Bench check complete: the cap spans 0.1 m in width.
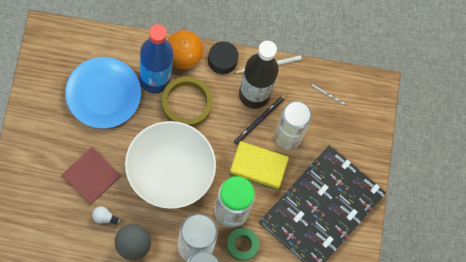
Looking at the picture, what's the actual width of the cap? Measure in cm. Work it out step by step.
Actual span ≈ 10.0 cm, as given
So the width is 10.0 cm.
